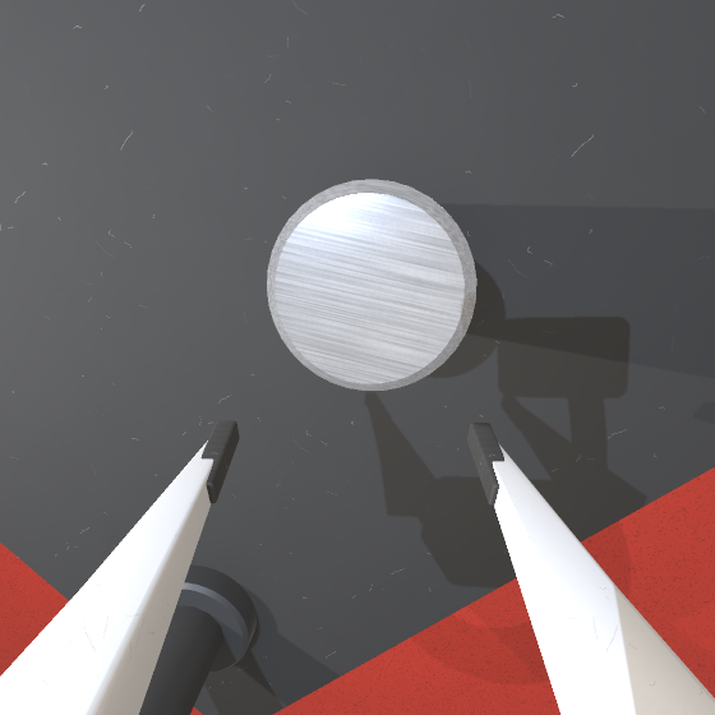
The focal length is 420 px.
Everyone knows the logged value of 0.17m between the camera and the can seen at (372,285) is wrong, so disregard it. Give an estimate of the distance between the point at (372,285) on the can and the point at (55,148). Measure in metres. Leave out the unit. 0.245
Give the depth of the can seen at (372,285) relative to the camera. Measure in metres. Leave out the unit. 0.126
